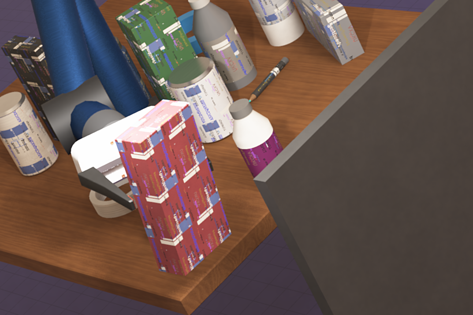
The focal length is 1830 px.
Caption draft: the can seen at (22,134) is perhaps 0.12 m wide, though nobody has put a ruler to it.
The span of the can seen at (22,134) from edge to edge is 0.07 m.
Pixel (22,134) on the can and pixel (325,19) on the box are 0.5 m apart.
